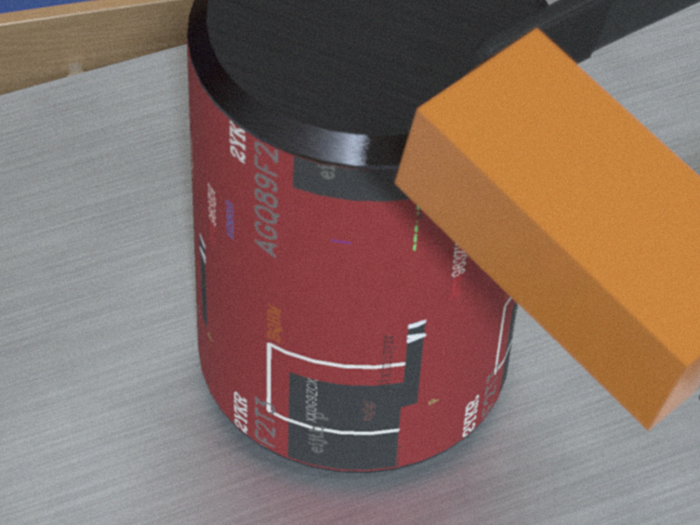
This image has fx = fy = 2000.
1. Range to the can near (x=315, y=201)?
I'd say 15.2 inches.
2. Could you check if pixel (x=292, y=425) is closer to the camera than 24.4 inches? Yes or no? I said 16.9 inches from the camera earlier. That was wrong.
yes
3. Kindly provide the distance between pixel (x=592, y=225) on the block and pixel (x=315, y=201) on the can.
Estimated: 4.3 inches.
